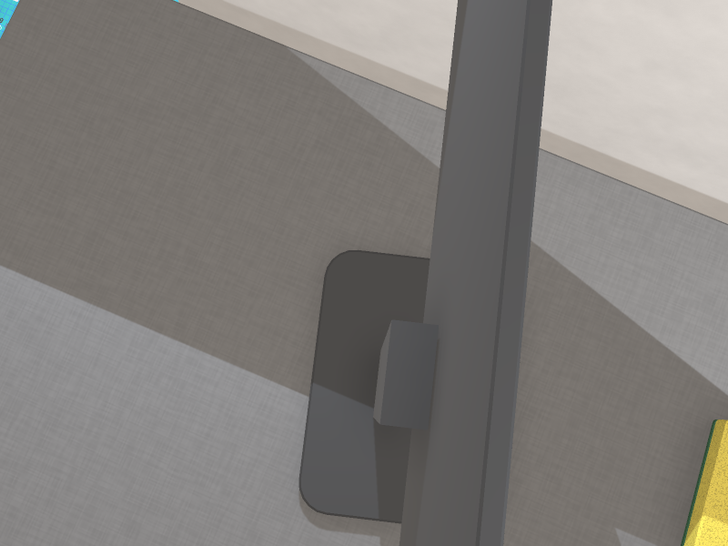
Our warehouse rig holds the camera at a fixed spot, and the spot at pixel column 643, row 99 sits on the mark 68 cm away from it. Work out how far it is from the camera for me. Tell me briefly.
Depth: 68 cm.
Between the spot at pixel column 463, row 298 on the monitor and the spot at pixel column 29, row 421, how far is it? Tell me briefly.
38 cm
